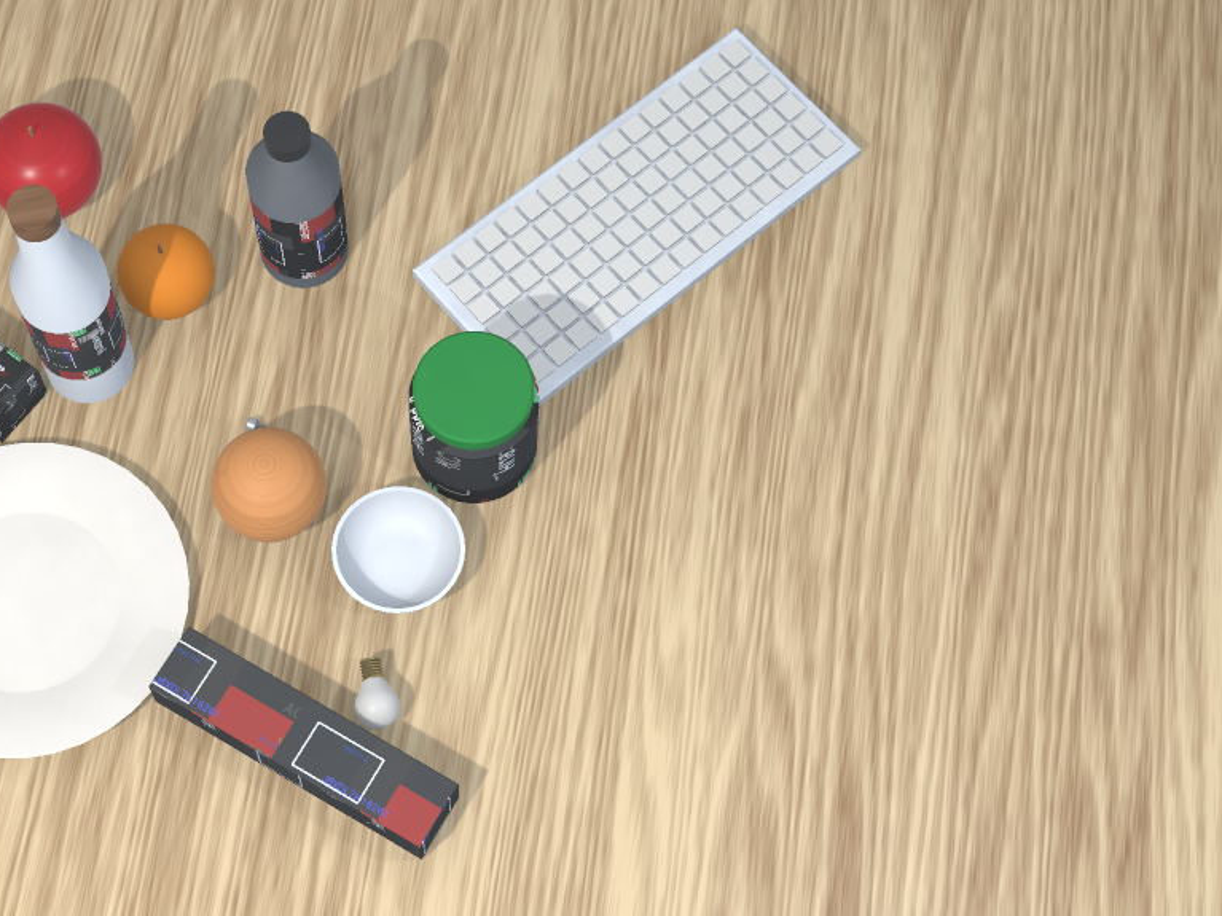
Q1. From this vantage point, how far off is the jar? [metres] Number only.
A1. 1.5

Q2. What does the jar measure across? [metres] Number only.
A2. 0.08

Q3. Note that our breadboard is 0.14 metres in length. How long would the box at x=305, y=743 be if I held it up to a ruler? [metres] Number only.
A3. 0.2

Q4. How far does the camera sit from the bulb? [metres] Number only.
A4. 1.5

